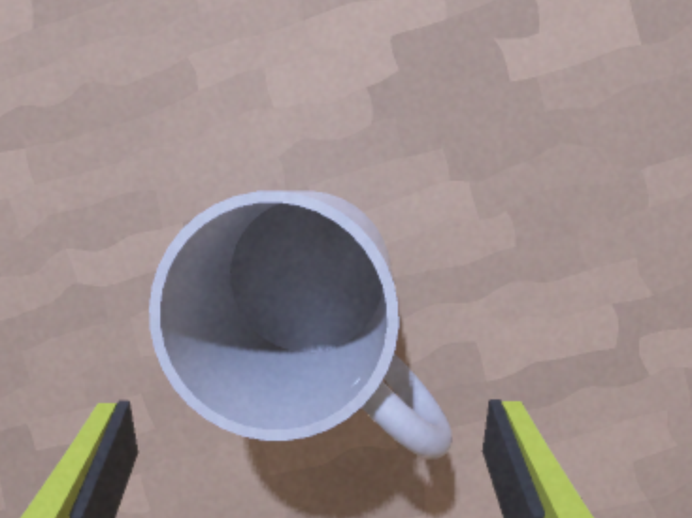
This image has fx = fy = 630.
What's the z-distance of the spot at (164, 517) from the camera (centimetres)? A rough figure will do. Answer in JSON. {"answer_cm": 27}
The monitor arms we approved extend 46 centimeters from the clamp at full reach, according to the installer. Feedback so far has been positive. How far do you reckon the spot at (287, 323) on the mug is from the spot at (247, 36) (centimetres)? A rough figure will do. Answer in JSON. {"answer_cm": 12}
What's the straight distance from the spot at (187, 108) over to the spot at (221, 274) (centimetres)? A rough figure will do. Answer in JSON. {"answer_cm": 7}
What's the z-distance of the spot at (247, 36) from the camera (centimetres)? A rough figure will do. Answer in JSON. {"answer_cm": 25}
